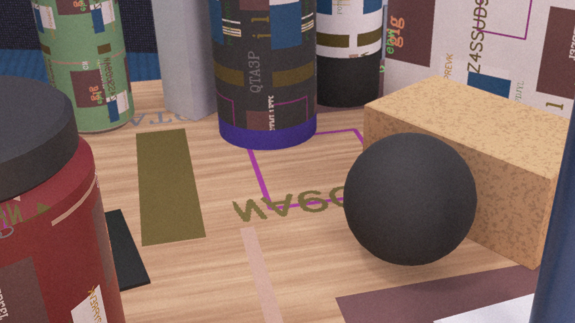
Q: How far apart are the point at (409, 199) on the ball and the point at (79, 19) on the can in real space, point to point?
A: Approx. 255 millimeters.
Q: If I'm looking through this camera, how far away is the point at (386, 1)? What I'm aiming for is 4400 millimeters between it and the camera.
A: Approx. 2125 millimeters.
